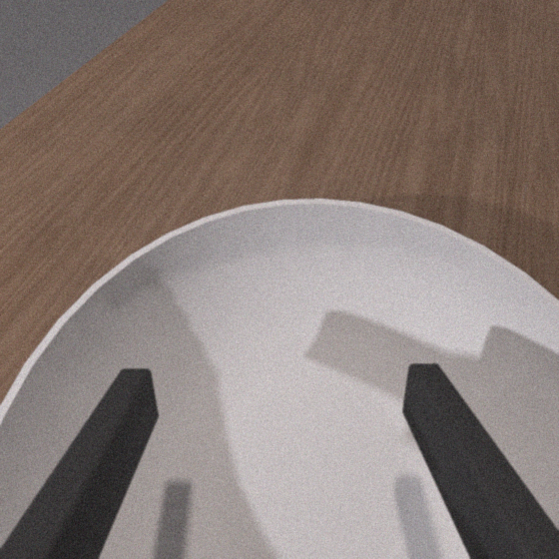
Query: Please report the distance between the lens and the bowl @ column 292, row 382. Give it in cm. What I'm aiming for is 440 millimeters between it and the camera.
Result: 16.4 centimetres
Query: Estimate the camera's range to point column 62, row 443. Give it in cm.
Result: 12.5 centimetres
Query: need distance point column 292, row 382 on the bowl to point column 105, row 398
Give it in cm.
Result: 9 centimetres
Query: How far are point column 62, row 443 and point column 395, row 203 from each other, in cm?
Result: 21.3 centimetres
